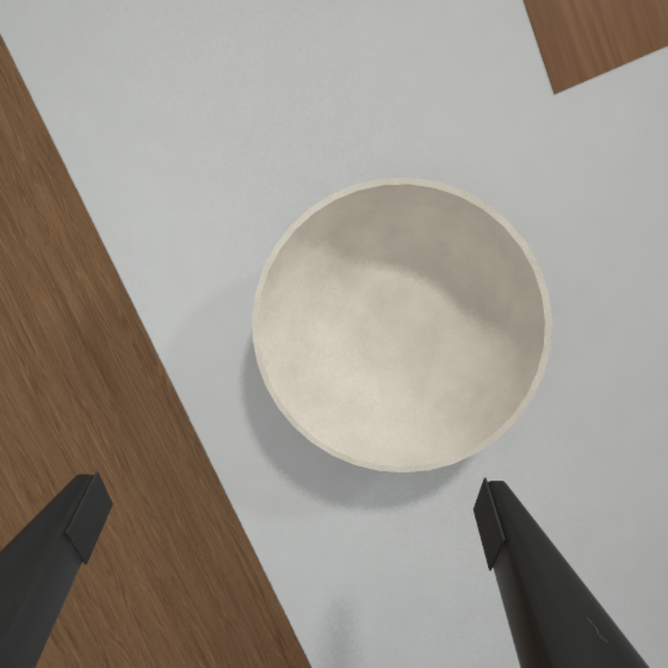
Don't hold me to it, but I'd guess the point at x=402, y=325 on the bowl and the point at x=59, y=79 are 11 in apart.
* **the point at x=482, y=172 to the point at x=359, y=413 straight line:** 6 in.
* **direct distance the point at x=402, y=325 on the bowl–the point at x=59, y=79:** 10 in.
